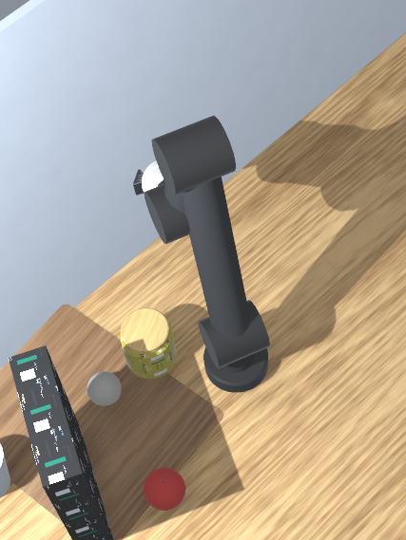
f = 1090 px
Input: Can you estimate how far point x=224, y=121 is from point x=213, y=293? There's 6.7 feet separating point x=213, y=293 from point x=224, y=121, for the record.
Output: 6.7 feet
